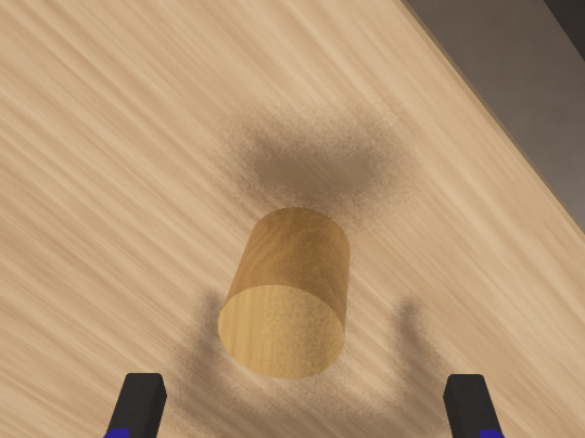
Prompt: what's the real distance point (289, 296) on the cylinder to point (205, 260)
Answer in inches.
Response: 2.9 inches

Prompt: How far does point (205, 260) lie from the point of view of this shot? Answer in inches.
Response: 9.1 inches

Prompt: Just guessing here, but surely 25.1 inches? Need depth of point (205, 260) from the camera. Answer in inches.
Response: 9.1 inches

